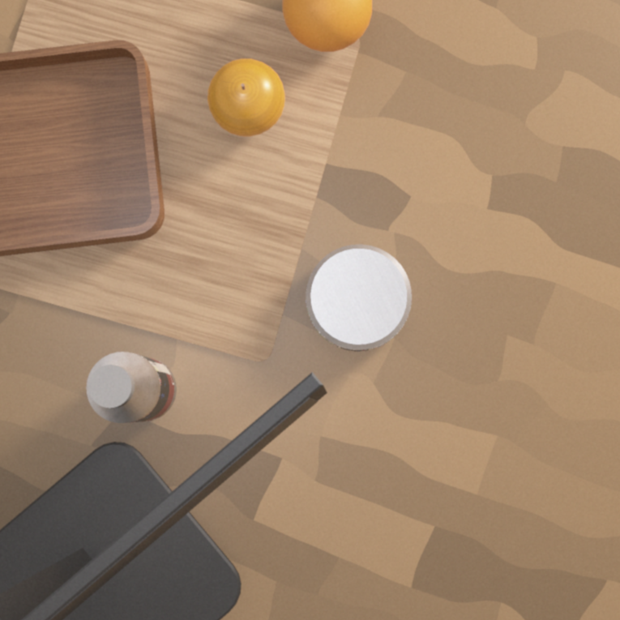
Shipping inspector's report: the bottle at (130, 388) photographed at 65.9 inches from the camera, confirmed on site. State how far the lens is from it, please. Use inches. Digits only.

65.9

